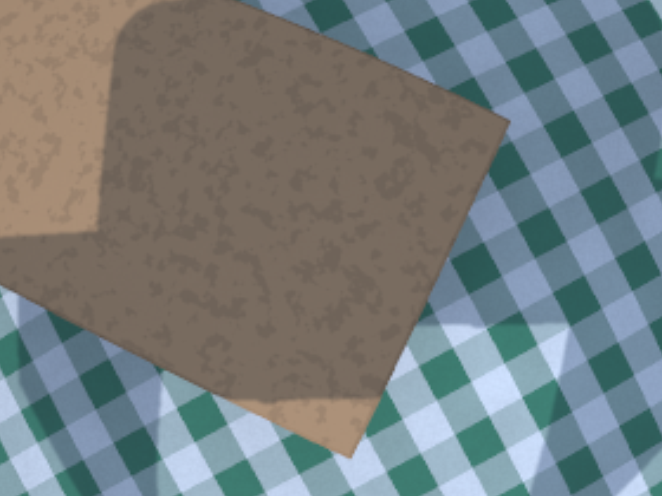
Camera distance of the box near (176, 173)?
Around 13.8cm.
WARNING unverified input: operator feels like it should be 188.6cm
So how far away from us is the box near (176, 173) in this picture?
Roughly 13.8cm.
